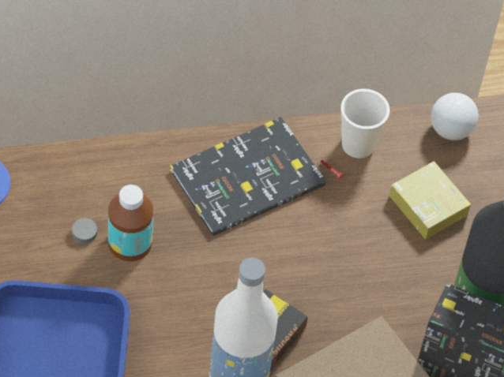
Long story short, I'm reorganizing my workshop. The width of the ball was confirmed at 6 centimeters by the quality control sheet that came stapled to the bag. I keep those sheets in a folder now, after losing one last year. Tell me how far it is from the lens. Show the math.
Actual size ≈ 6.0 cm (from the question)
Edge pixels: (438, 133), (471, 100)
Size in pixels = √((471 − 438)² + (133 − 100)²) = 47 px
Focal length ≈ 2020 px
Distance = focal length × actual size / size in pixels = 2020 × 6.0 / 47 = 257.9 cm
